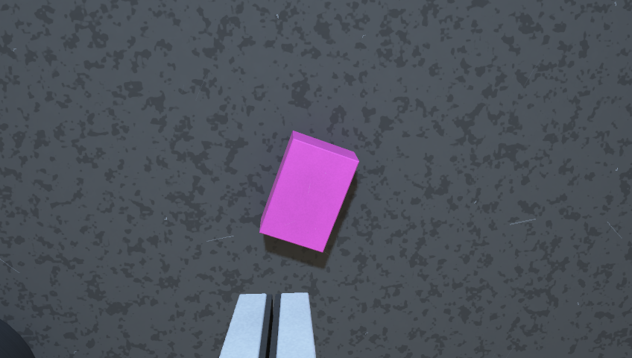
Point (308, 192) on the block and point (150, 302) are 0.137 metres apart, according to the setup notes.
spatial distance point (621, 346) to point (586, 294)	0.055 metres
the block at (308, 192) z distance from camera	0.299 metres
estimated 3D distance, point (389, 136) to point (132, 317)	0.21 metres
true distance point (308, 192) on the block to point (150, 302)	0.137 metres
